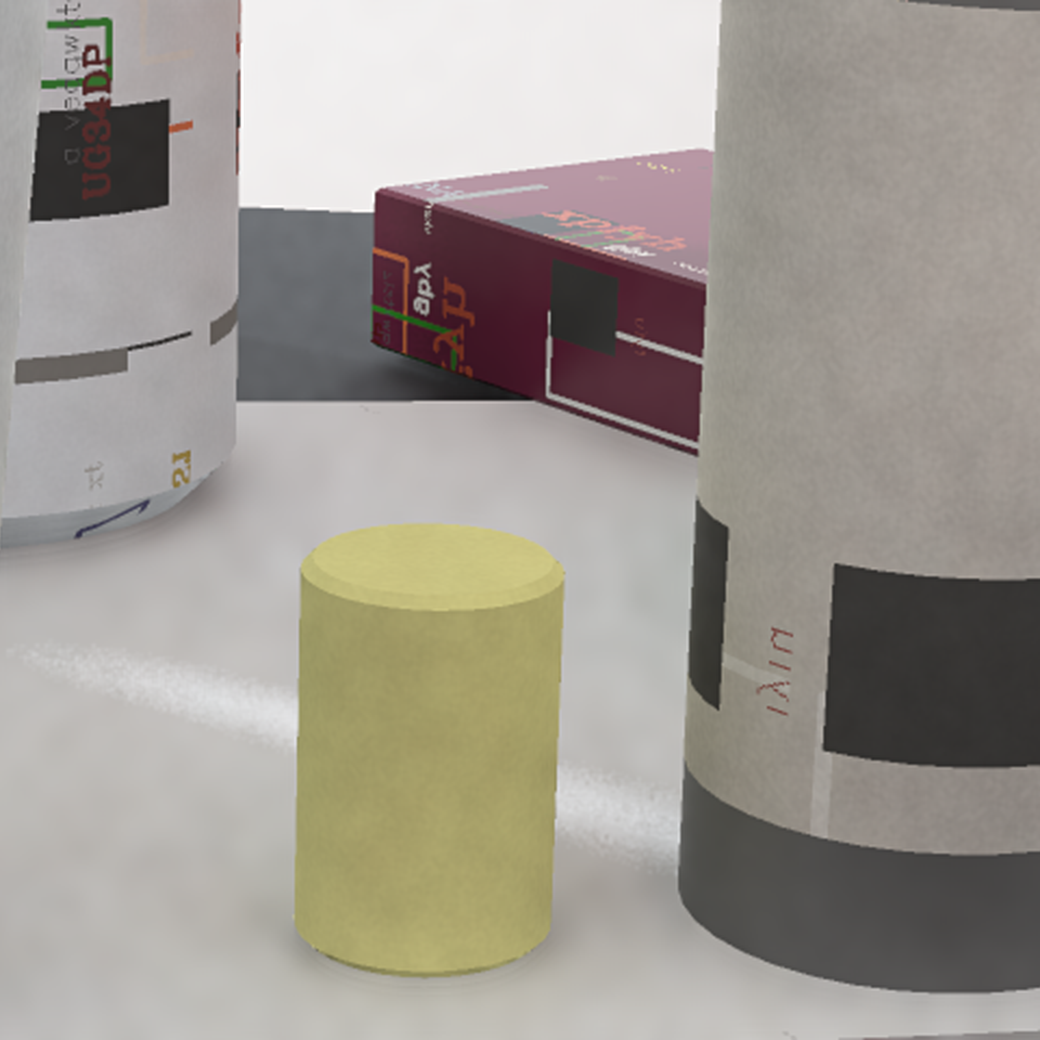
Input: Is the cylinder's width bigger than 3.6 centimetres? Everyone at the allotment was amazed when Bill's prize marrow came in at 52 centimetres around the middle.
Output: No
